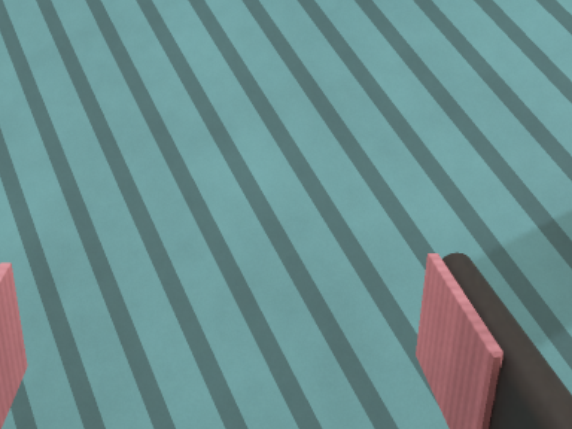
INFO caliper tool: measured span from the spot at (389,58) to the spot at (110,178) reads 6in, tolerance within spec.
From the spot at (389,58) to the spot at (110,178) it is 6in.
